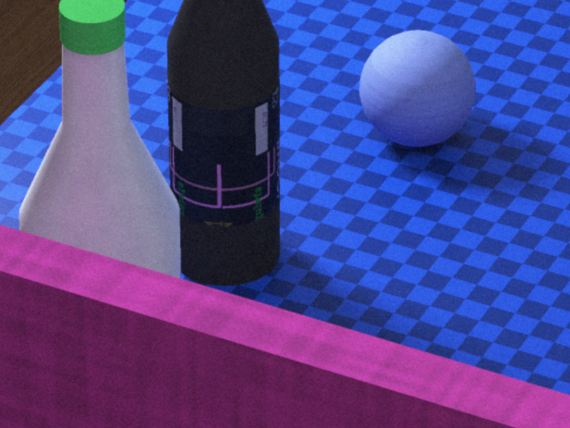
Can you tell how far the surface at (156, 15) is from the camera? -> The distance from the camera to the surface at (156, 15) is 221.5 centimeters.
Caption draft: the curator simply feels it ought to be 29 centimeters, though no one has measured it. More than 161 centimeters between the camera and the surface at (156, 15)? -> yes
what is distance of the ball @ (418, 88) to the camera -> The ball @ (418, 88) has a depth from the camera of 205.3 centimeters.
